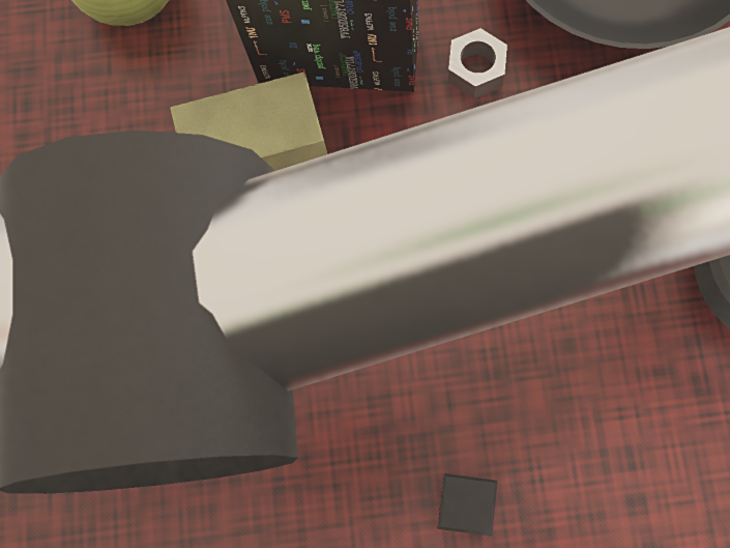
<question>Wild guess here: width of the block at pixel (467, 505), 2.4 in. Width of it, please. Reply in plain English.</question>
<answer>Close to 1 in.</answer>
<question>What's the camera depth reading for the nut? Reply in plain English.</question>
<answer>That's 21.9 in.</answer>
